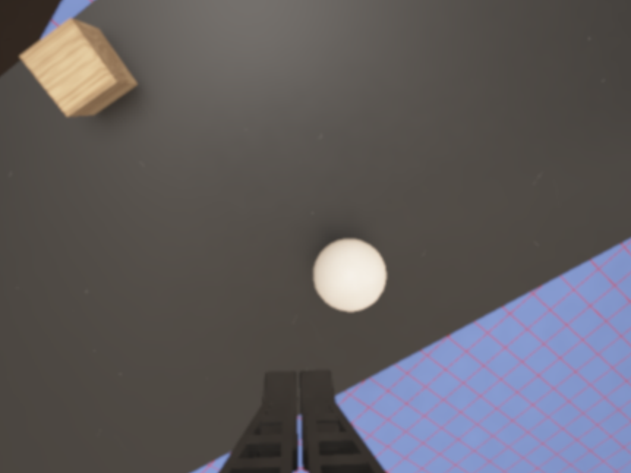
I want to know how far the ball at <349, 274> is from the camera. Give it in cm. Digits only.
20.4

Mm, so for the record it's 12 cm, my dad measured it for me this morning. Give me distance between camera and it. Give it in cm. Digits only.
12

